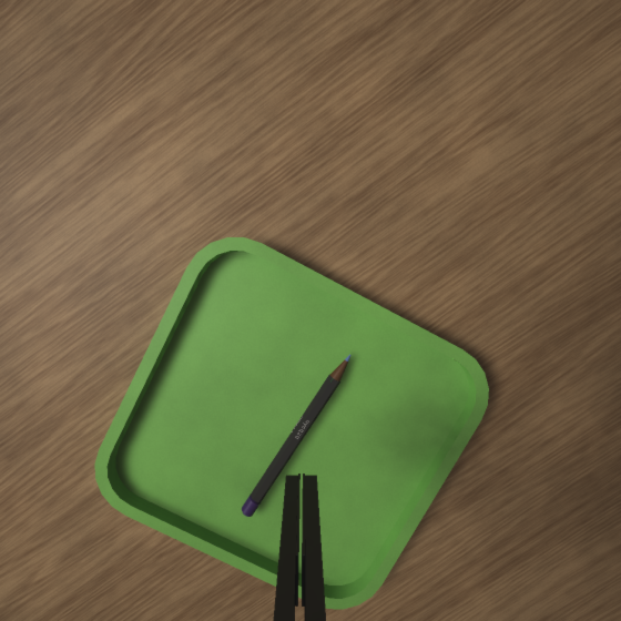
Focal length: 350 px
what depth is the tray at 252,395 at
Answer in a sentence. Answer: The distance between the lens and the tray at 252,395 is 0.188 m.
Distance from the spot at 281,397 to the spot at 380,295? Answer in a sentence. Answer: The 3D distance between the spot at 380,295 and the spot at 281,397 comes to 0.076 m.
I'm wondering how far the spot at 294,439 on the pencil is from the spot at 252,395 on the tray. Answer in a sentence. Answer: The straight-line distance between the spot at 252,395 on the tray and the spot at 294,439 on the pencil is 0.032 m.
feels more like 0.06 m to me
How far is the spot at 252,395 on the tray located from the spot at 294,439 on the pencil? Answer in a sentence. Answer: The direct distance between the spot at 252,395 on the tray and the spot at 294,439 on the pencil works out to 0.032 m.
